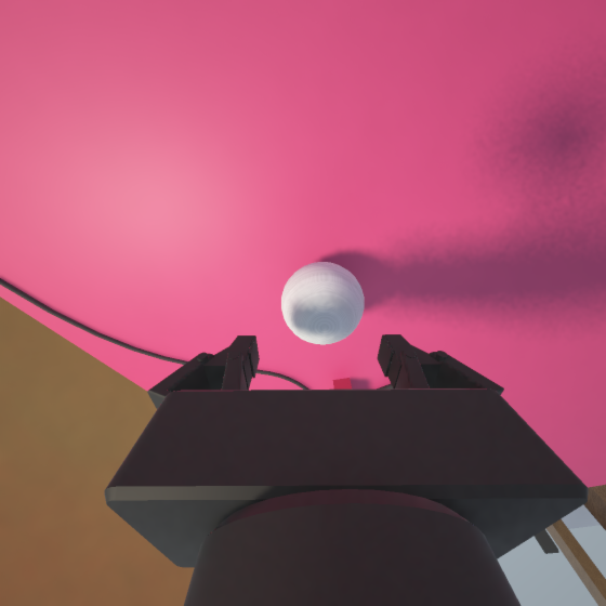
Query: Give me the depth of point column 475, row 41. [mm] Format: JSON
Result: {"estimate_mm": 121}
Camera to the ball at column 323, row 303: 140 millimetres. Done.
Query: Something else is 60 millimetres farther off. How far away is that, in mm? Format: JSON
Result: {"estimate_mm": 200}
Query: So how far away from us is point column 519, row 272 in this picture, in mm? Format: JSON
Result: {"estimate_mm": 191}
